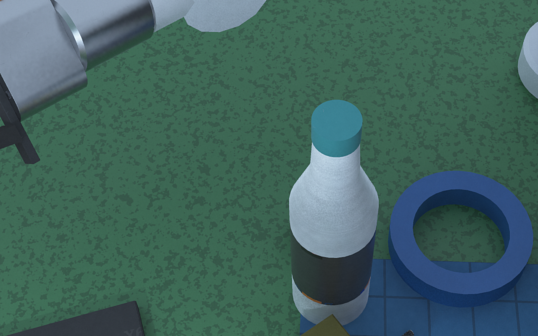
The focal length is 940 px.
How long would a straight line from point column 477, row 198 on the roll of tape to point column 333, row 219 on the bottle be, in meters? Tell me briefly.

Just about 0.211 metres.

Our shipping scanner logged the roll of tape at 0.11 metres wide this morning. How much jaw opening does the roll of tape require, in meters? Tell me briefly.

Using the given value, 0.11 metres.

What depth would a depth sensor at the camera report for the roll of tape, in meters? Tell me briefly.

0.758 metres.

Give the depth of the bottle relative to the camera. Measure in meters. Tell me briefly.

0.594 metres.

